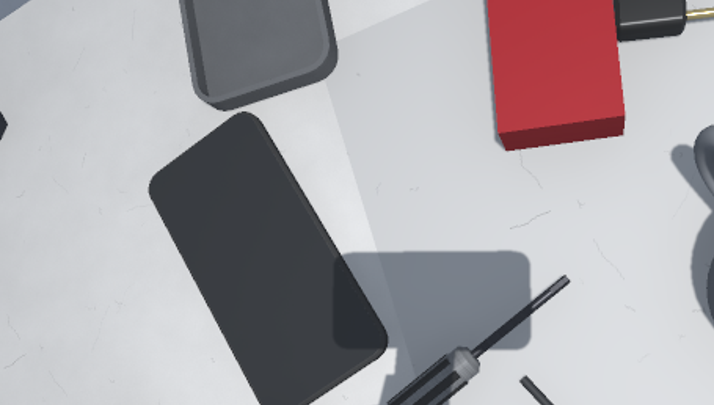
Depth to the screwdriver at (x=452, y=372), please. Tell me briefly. 31 cm.
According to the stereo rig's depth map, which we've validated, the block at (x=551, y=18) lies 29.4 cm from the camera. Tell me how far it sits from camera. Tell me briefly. Depth: 29.4 cm.
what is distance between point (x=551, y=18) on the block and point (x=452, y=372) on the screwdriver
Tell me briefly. I get 15.8 cm.
